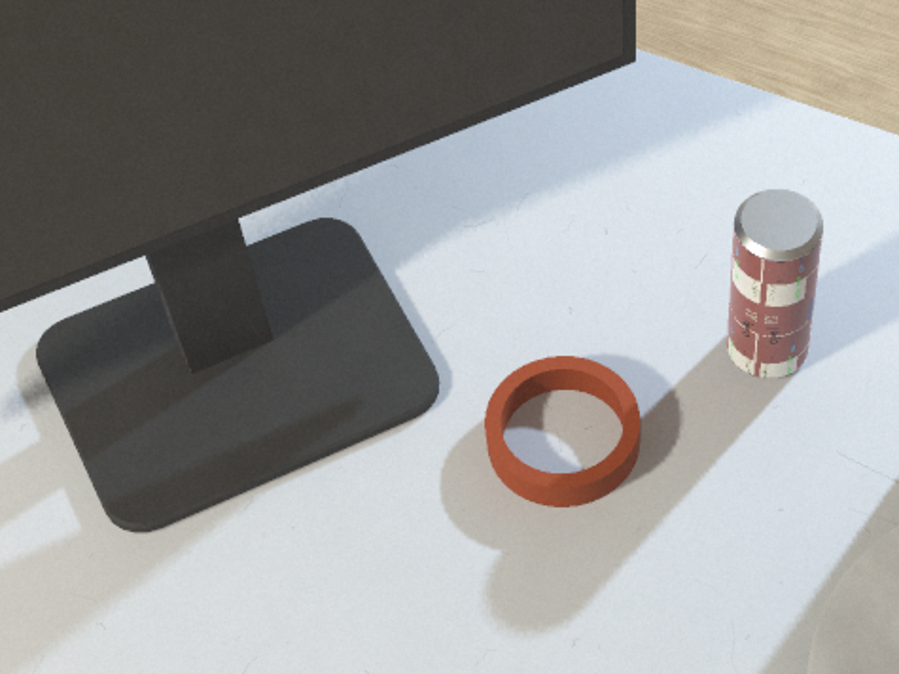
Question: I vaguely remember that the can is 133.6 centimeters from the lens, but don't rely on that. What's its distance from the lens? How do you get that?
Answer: True size ≈ 5.0 cm
Endpoints: (732, 281), (815, 286)
Size in the image = √((815 − 732)² + (286 − 281)²) = 83 px
Focal length ≈ 1980 px
Distance from the camera = focal length × true size / size in the image = 1980 × 5.0 / 83 = 119.3 cm
